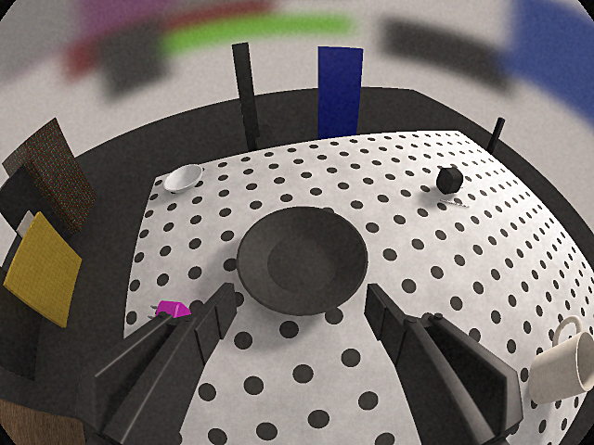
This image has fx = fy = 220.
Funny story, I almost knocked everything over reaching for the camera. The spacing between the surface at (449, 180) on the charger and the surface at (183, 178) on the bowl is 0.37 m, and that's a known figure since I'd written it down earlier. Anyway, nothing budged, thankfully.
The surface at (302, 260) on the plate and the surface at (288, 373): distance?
Straight line: 0.097 m.
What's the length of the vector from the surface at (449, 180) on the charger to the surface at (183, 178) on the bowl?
No need to estimate: it's 0.37 m.
